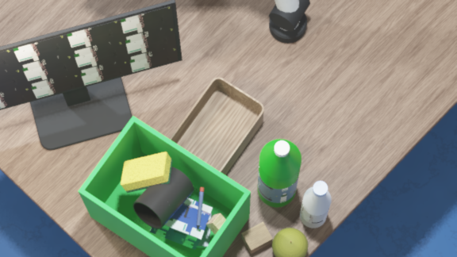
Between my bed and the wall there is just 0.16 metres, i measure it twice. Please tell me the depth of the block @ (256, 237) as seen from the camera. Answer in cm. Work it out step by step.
Real size ≈ 5.5 cm
Edge pixels: (246, 244), (267, 231)
Apparent size = sqrt((267 - 246)^2 + (244 - 231)^2) = 25 px
Focal length ≈ 1180 px
Distance from the camera = focal length * real size / apparent size = 1180 * 5.5 / 25 = 259.6 cm
